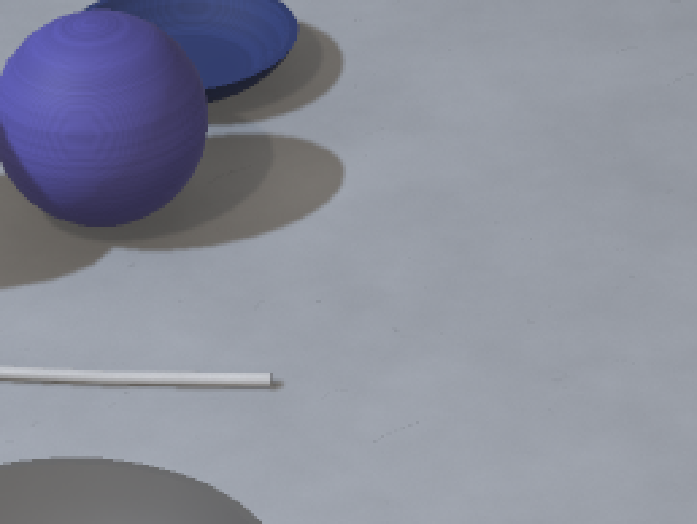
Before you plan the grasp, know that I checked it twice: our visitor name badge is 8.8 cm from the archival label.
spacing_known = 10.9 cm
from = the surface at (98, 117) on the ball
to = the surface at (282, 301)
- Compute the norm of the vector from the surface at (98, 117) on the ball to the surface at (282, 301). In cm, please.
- 10.9 centimetres
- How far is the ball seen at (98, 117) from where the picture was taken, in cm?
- about 149.6 centimetres
